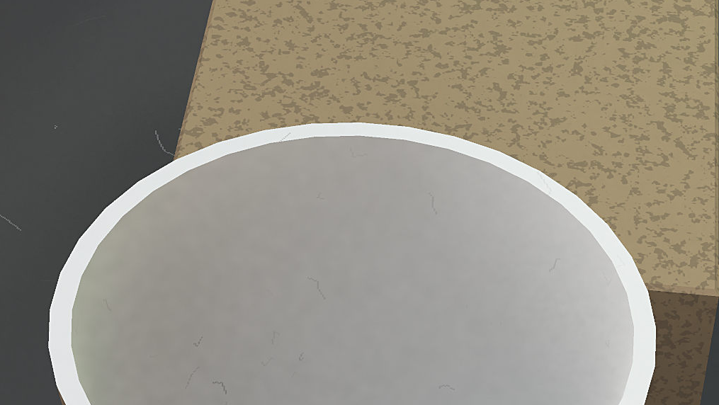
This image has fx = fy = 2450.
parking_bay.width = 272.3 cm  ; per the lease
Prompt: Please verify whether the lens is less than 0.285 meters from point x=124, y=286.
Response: nope

